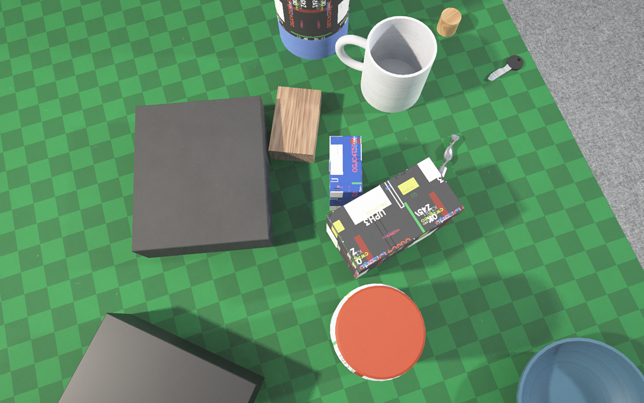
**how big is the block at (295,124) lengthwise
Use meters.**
0.087

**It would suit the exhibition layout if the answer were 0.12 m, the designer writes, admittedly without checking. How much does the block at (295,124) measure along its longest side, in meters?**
0.087

